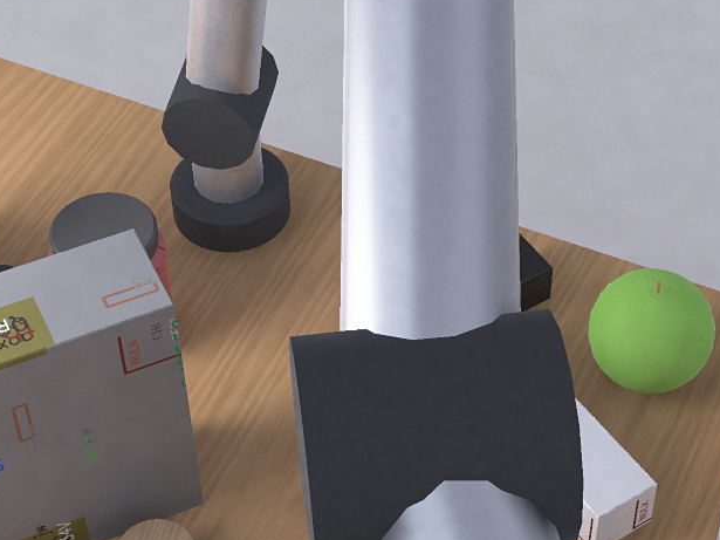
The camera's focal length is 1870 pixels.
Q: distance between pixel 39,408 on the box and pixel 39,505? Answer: 86 millimeters
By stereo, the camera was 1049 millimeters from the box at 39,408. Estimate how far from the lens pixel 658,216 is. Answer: 2443 millimeters
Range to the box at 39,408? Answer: 1049 millimeters
